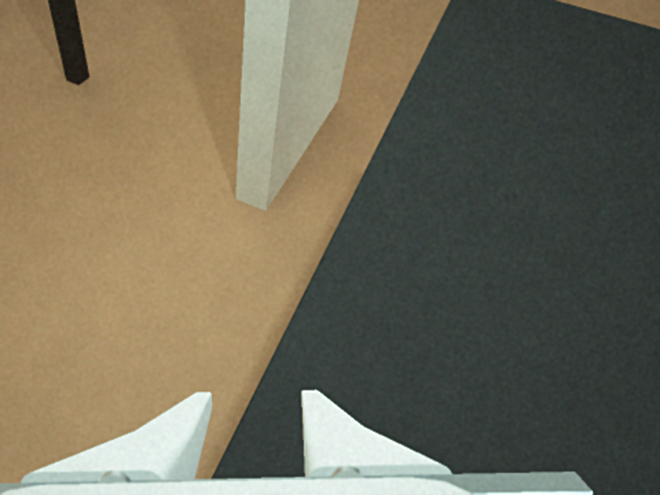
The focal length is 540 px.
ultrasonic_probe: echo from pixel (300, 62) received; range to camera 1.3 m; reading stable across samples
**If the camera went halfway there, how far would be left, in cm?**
65 centimeters

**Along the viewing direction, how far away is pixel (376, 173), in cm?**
49.5 centimeters

